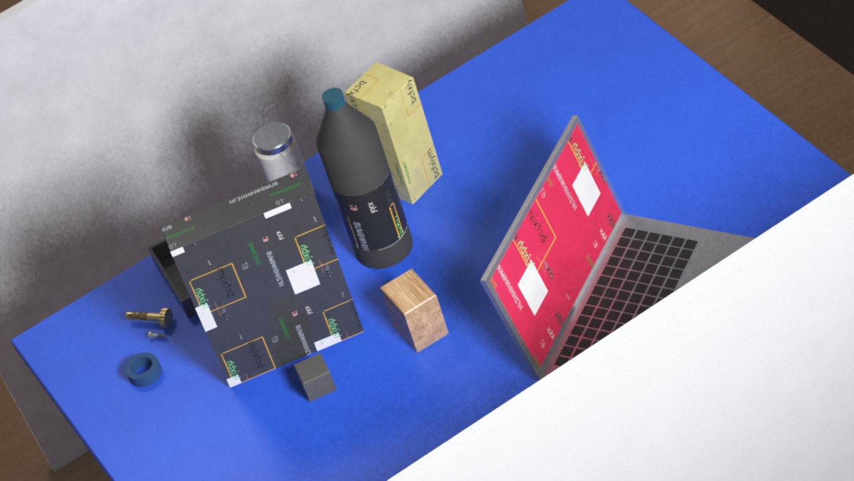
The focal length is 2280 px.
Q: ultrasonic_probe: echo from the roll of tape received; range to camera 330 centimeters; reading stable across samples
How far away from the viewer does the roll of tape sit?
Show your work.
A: Depth = 330.0 cm (as stated)
So the depth is 330.0 cm.
